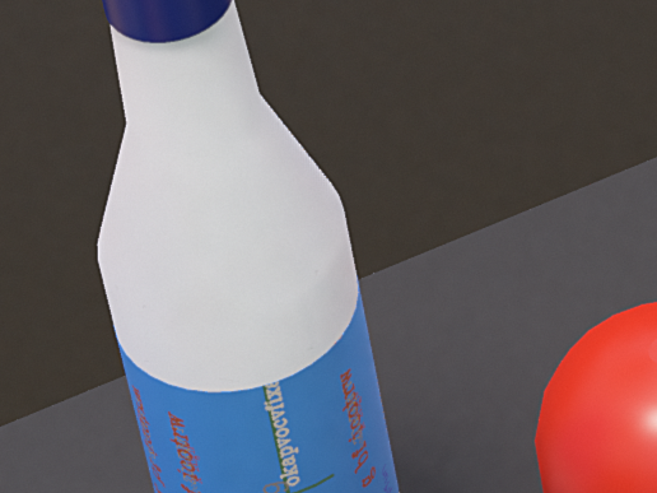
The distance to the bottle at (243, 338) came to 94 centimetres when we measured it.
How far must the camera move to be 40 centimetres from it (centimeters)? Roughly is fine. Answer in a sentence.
Going by the figure you gave, it's 54 centimetres.

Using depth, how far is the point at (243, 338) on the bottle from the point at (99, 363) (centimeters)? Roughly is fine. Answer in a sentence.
A string stretched from the point at (243, 338) on the bottle to the point at (99, 363) would measure 55 centimetres.

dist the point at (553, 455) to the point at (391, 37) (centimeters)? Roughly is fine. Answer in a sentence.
A string stretched from the point at (553, 455) to the point at (391, 37) would measure 46 centimetres.

